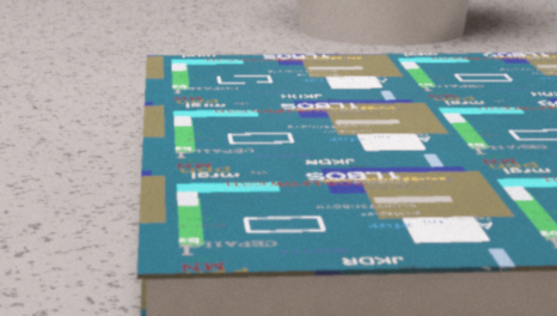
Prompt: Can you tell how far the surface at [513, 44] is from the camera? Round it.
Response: roughly 54 cm

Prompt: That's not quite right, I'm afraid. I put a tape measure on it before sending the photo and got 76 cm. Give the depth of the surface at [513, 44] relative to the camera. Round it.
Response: 76 cm

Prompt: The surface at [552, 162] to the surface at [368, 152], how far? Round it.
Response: roughly 5 cm

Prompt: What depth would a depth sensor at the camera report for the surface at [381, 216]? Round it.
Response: roughly 38 cm

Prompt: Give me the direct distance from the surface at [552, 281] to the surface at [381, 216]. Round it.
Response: roughly 5 cm

